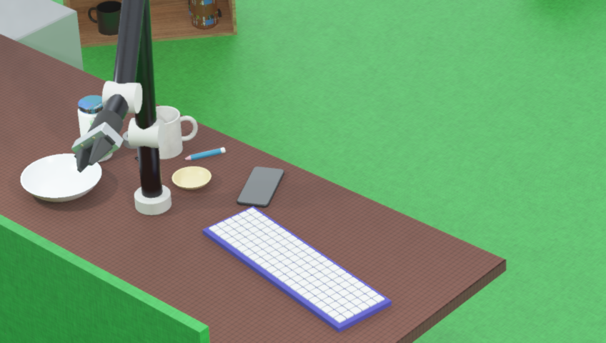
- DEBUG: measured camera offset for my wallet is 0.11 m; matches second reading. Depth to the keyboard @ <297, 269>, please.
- 3.43 m
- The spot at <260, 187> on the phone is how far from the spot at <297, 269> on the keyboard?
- 0.32 m
